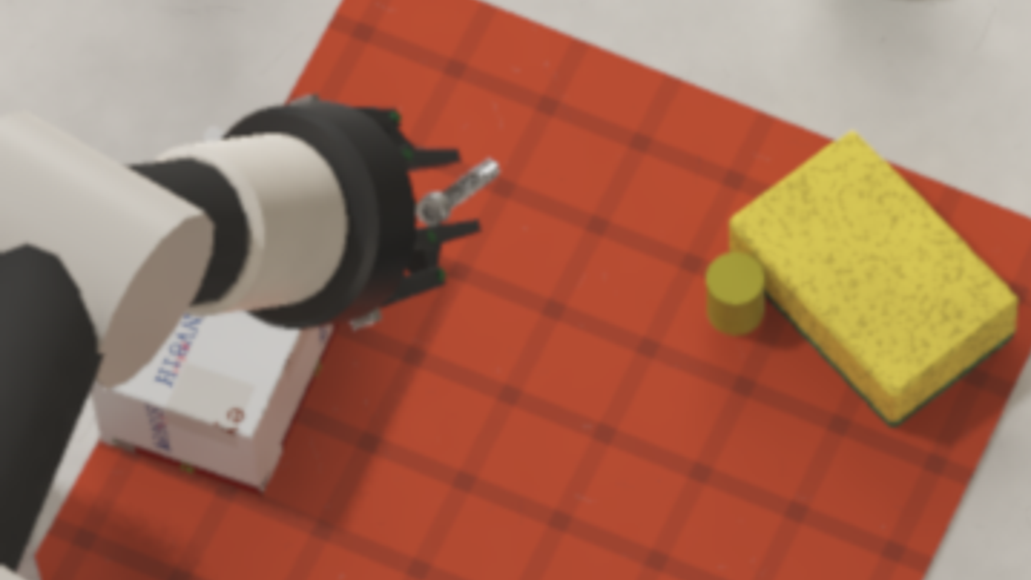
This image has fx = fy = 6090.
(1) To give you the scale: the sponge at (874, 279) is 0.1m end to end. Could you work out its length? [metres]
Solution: 0.1m.
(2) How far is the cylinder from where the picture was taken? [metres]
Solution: That's 2.3m.
